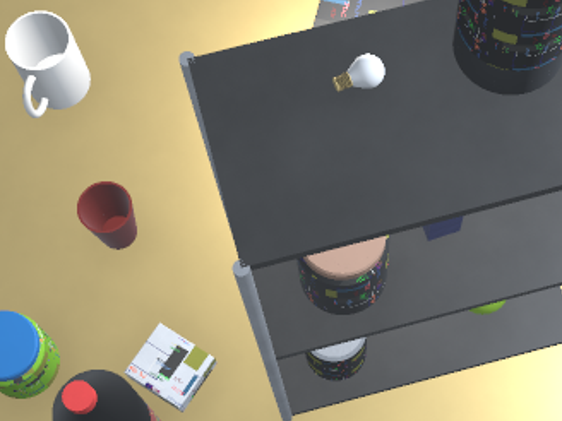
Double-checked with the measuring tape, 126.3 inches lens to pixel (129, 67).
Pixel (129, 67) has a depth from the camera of 126.3 inches.
